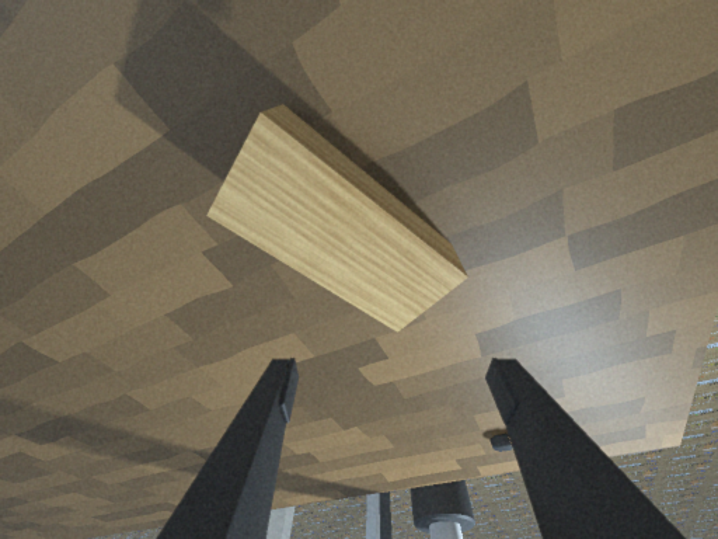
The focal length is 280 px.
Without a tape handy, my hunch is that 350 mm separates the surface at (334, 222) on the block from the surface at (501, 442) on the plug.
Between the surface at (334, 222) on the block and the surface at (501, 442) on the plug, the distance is 300 mm.
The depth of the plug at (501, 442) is 288 mm.
